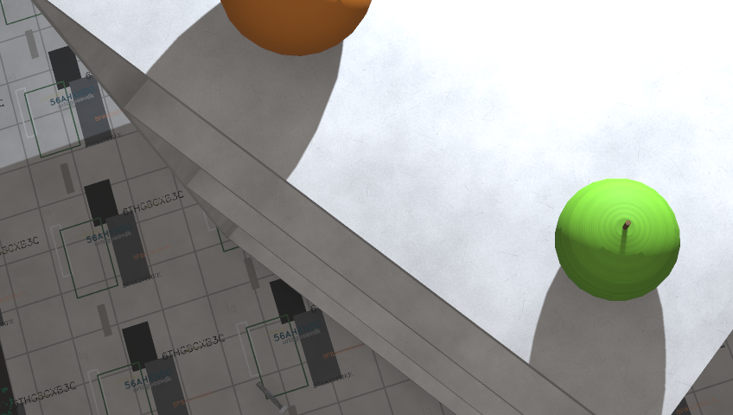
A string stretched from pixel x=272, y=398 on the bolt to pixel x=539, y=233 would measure 759 mm.
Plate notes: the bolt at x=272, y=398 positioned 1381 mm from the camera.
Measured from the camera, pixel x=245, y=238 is 1422 mm away.
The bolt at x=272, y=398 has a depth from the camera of 1381 mm.
